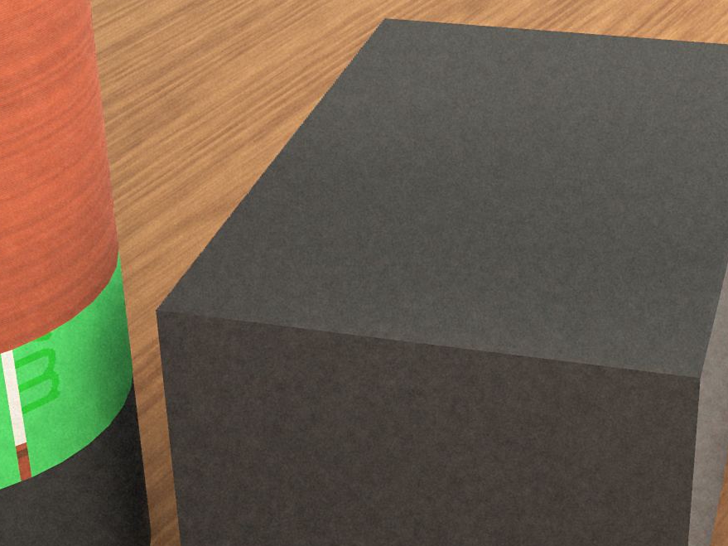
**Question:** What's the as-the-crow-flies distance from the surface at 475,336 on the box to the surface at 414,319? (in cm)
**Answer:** Roughly 1.2 centimeters.

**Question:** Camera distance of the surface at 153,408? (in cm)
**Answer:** Roughly 40.3 centimeters.

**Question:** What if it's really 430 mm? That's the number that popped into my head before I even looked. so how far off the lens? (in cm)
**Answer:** Roughly 40.3 centimeters.

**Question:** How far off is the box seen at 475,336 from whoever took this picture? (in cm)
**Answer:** Roughly 28.3 centimeters.

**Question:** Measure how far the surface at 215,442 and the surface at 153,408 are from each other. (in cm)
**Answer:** Roughly 9.9 centimeters.

